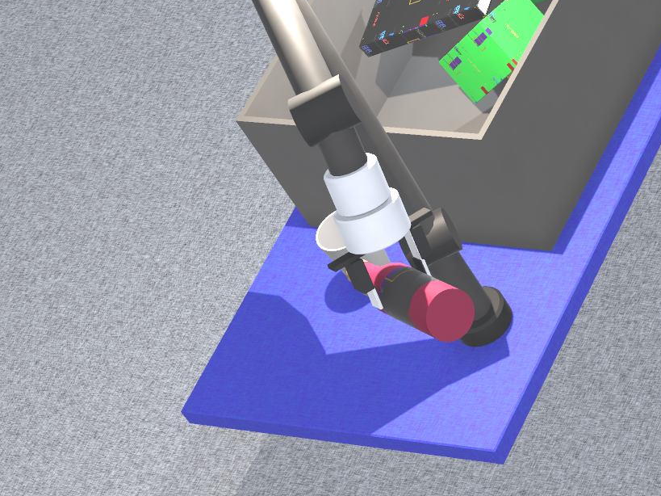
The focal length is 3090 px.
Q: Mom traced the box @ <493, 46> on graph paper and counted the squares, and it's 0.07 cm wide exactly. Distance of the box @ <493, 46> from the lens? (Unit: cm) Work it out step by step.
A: 0.07 cm can't be right, so I'll go by the picture.
True size ≈ 7.3 cm
Opposite edges: (477, 23), (515, 66)
Size in pixels = sqrt((515 - 477)^2 + (66 - 23)^2) = 57 px
Distance from the camera = focal length * true size / size in pixels = 3090 * 7.3 / 57 = 395.7 cm
